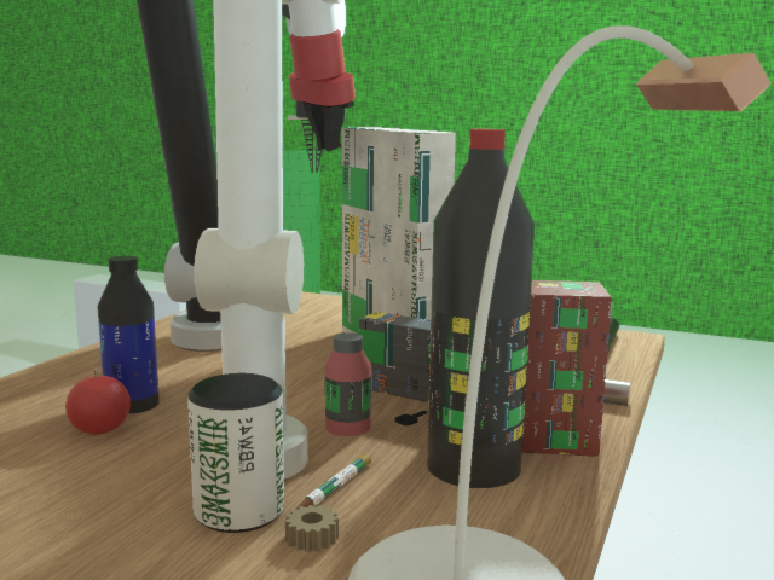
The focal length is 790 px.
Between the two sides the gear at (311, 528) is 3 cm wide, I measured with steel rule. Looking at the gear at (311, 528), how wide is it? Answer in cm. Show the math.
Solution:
True size = 3.0 cm, as given
There's nothing to calculate: the width is 3.0 cm.
